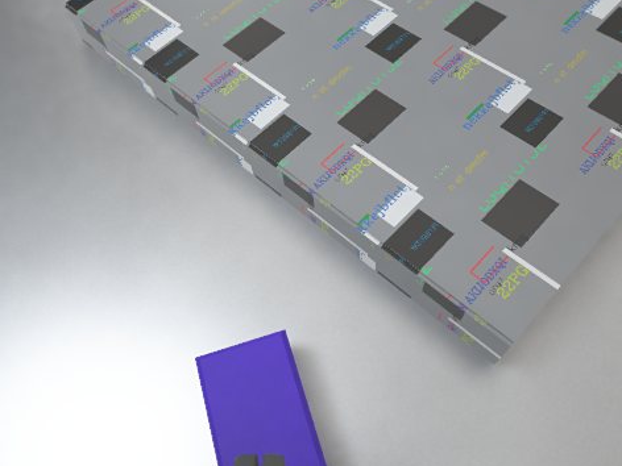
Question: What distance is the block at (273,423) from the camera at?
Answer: 0.124 m

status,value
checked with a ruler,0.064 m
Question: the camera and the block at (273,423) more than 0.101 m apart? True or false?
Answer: false

